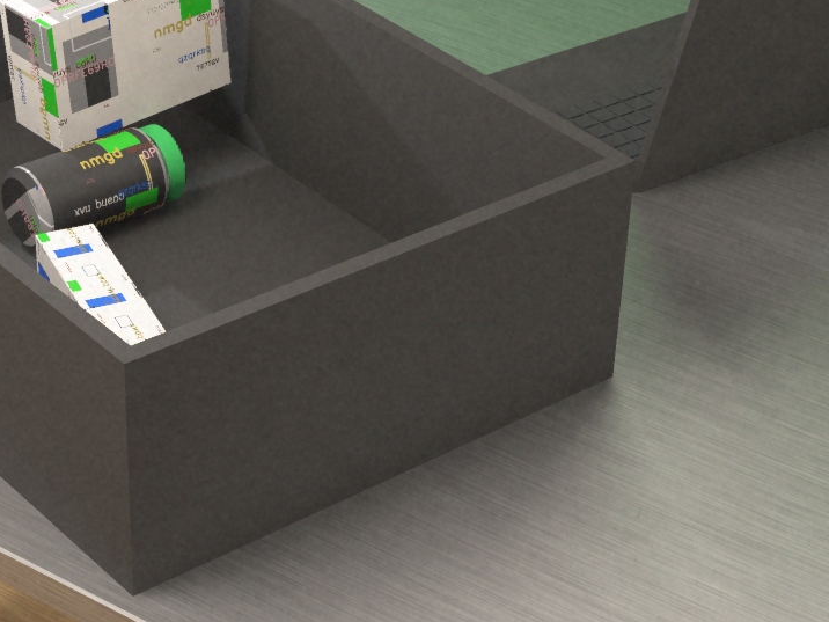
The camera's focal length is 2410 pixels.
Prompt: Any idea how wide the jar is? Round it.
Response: Roughly 6 centimetres

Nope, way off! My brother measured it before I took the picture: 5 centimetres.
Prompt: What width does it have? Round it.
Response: 5 centimetres

